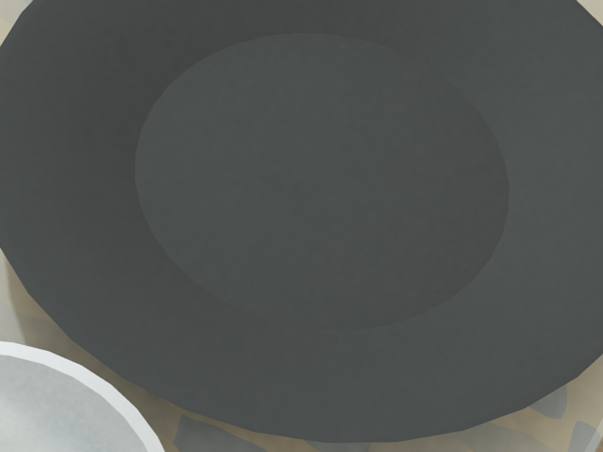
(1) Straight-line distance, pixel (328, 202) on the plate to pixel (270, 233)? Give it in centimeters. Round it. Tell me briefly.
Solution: 2 centimeters
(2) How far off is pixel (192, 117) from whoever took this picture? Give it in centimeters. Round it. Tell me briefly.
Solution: Close to 32 centimeters.
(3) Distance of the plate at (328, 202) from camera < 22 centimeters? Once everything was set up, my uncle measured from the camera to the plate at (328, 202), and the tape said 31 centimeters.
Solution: no
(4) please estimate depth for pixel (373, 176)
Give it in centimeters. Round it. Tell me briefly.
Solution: It's 32 centimeters away.
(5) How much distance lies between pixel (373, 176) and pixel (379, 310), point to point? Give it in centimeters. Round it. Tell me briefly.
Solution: 4 centimeters
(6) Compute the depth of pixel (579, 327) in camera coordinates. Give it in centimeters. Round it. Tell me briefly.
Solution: 28 centimeters from the camera.
